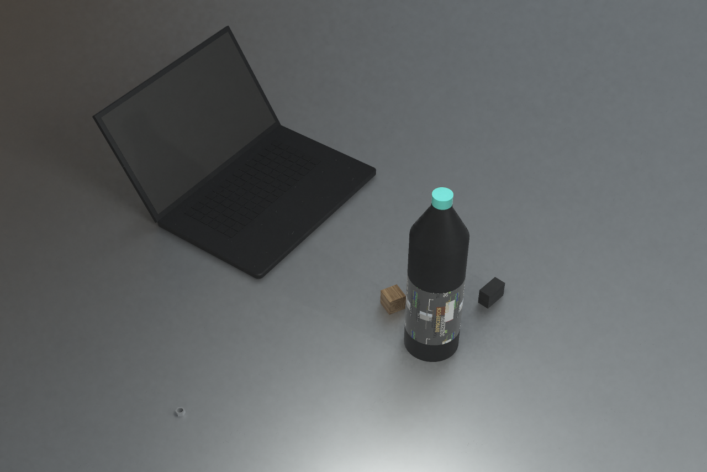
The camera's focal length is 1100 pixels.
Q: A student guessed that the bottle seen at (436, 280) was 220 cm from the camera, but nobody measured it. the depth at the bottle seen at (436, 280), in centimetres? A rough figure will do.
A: 160 cm
